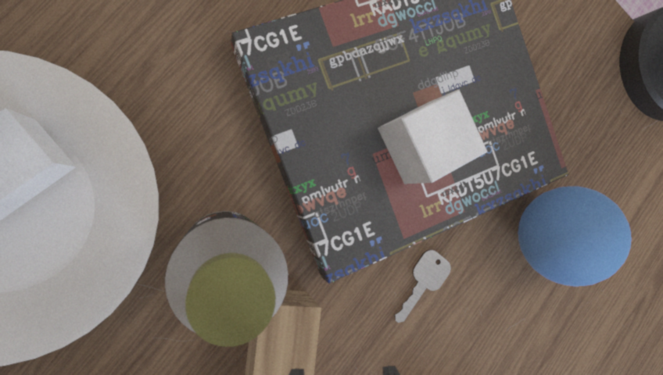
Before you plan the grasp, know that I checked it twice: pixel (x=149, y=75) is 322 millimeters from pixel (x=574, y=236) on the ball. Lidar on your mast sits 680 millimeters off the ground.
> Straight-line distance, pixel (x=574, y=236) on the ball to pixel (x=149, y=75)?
322 millimeters
